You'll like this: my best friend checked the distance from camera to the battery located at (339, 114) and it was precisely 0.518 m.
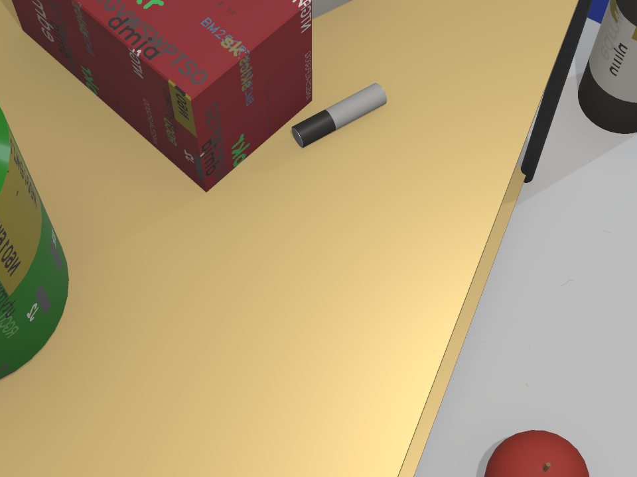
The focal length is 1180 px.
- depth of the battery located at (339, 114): 0.518 m
